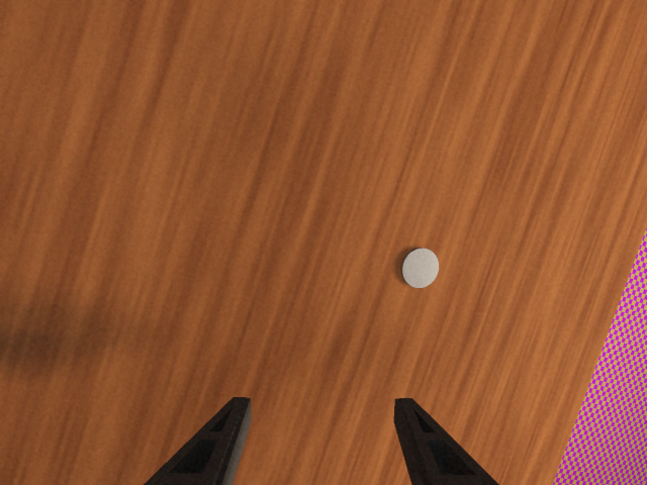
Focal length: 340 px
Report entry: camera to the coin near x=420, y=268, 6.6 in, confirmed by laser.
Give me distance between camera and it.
6.6 in

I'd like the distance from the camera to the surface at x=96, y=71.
~4.9 in

